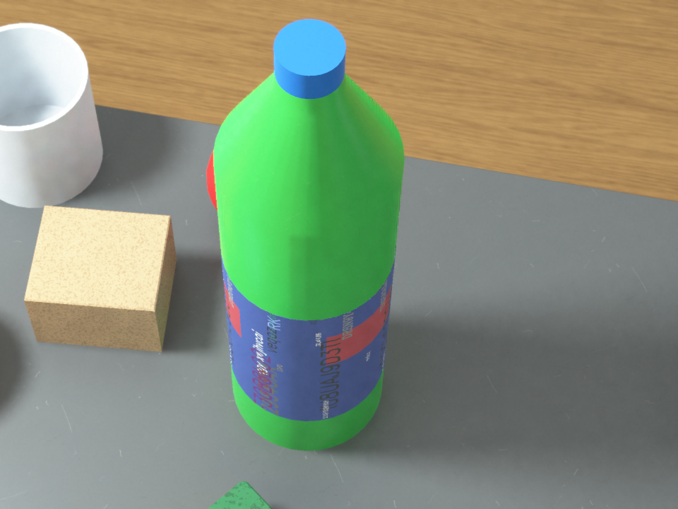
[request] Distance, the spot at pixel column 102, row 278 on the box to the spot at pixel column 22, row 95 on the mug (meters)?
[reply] 0.173 m
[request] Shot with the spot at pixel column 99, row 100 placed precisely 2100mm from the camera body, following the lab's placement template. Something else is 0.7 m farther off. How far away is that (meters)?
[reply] 2.8 m
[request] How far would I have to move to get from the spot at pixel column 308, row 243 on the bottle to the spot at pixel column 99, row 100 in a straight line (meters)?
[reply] 1.463 m
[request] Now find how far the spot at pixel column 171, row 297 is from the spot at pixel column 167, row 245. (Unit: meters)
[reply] 0.044 m
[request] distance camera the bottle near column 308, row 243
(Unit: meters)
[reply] 0.685 m
